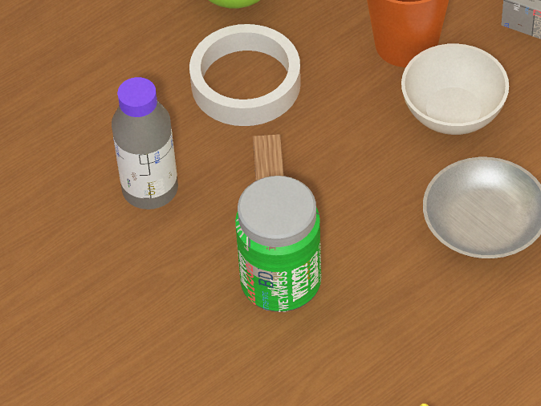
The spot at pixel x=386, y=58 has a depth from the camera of 1.72 metres.
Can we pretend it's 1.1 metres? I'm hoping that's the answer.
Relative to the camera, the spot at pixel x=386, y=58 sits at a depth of 1.72 metres.
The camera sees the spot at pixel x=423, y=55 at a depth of 1.68 metres.
